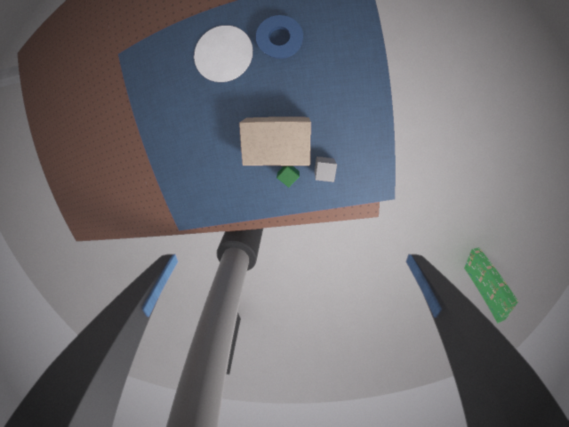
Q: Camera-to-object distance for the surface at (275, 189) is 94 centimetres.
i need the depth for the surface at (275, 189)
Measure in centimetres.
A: 94
